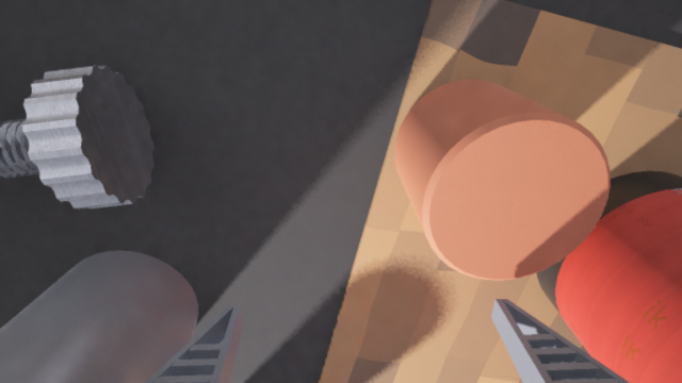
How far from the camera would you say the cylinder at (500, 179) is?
Approx. 9.4 centimeters
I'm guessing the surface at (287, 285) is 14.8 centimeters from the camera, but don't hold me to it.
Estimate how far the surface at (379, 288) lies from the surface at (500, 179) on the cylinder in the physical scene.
Approx. 8.2 centimeters
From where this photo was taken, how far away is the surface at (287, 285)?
Approx. 16.2 centimeters
